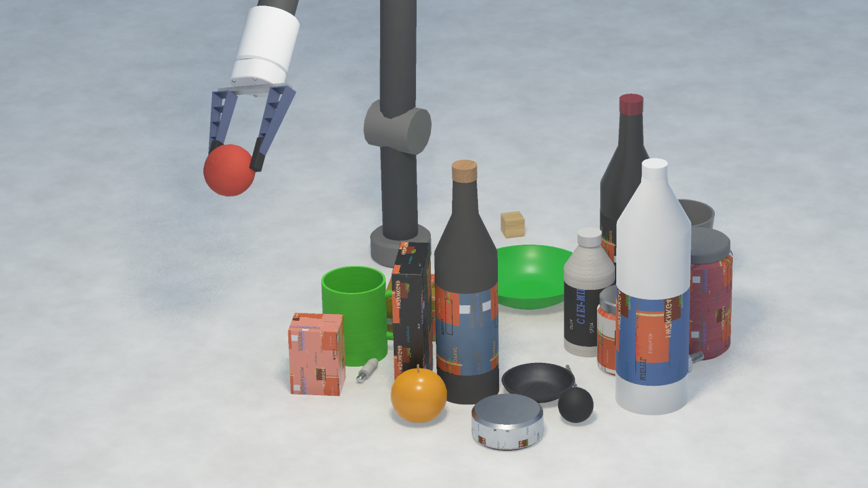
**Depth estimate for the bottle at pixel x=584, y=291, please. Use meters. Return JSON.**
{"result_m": 3.53}

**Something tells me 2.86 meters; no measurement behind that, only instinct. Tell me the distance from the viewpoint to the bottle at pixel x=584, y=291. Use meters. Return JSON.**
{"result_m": 3.53}

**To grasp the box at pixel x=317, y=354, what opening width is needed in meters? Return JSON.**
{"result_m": 0.07}

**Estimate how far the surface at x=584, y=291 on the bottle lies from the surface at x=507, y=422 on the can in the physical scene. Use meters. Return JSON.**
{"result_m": 0.26}

